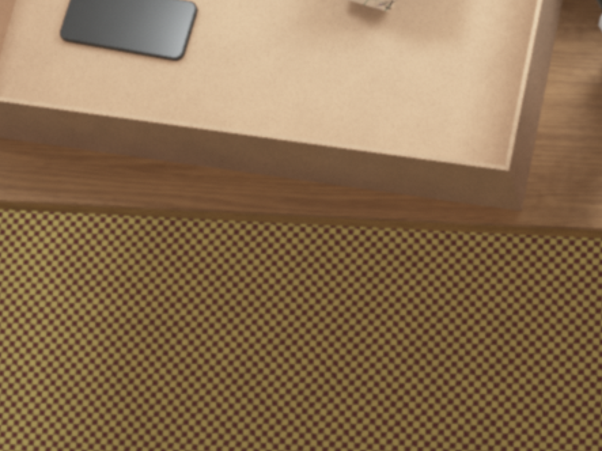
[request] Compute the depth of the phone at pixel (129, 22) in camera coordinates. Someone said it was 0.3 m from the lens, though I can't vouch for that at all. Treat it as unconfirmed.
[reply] about 2.3 m
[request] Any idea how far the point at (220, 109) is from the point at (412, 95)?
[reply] about 0.2 m
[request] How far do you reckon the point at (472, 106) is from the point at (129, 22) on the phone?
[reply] about 0.4 m
